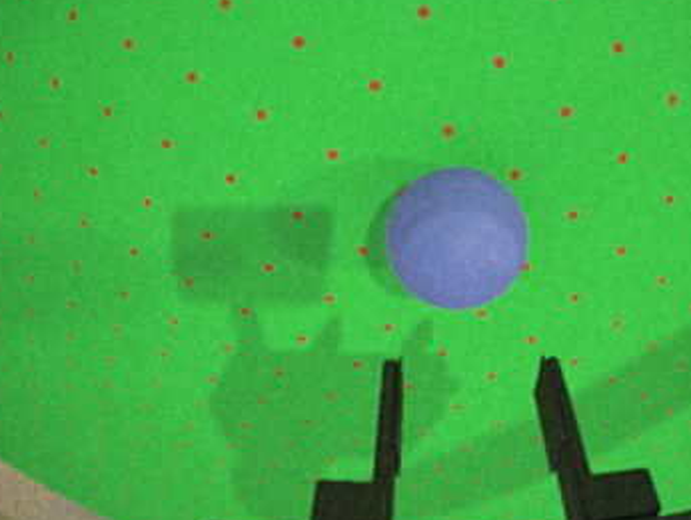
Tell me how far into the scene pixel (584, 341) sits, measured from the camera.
Roughly 24.4 cm from the viewpoint.
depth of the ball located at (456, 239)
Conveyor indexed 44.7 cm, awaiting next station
Roughly 15.8 cm from the viewpoint.
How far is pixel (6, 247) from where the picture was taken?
It's roughly 26.6 cm from the lens.
